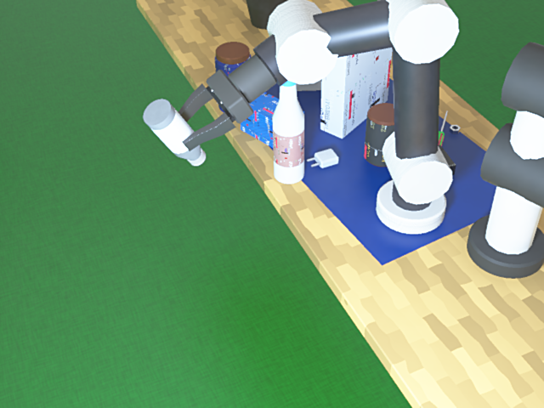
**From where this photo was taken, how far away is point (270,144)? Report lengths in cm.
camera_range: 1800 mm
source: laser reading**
180

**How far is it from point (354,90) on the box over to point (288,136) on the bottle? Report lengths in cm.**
25.8

